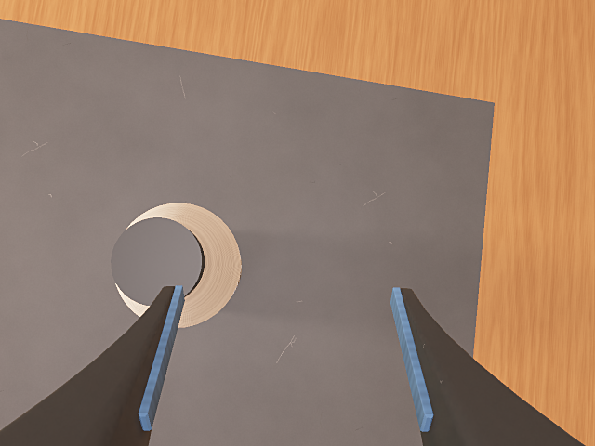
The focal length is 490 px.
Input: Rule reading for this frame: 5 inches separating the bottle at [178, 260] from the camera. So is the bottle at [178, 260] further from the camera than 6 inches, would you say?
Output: No
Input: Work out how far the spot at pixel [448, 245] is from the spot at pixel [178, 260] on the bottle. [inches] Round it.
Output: 7
